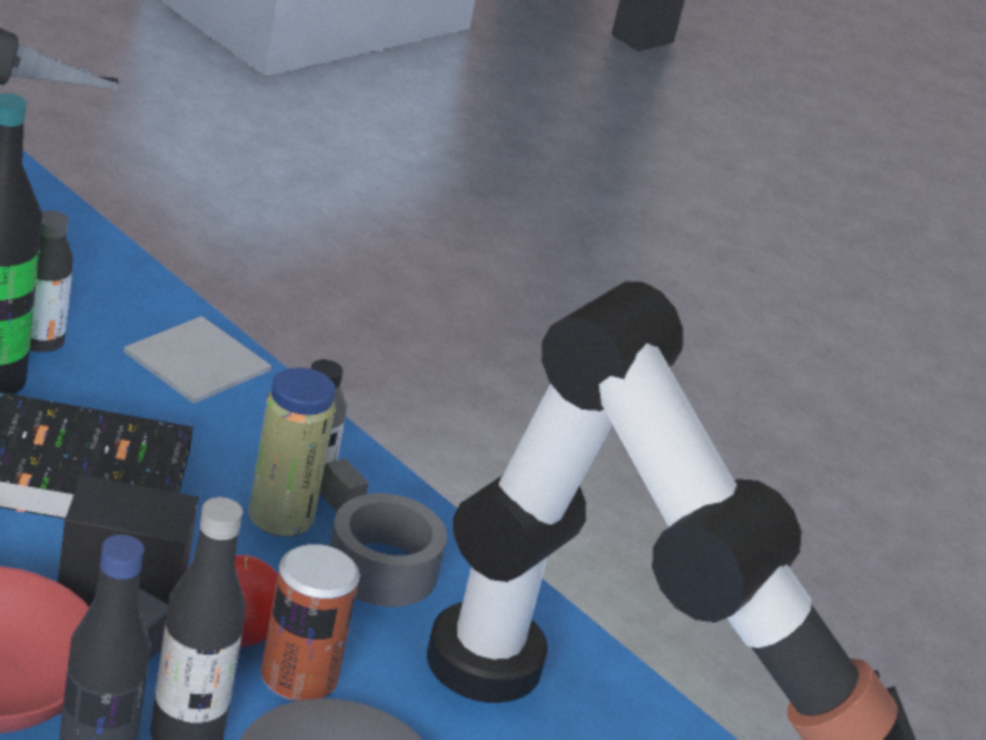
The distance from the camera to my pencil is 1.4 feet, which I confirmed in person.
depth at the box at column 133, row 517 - 6.3 feet
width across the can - 0.2 feet
